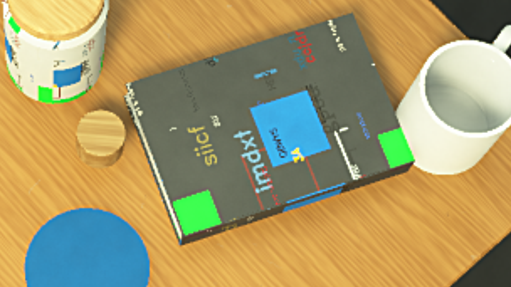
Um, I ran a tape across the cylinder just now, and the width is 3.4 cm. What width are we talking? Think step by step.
Actual span = 3.4 cm (your figure)
No estimate is needed, so the answer is 3.4 cm.
